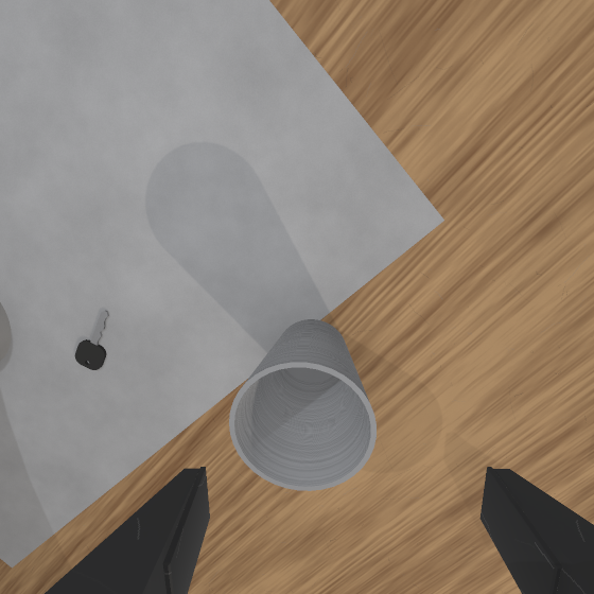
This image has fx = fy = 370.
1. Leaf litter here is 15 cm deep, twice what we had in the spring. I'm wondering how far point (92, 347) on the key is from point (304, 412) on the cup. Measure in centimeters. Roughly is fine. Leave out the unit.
19
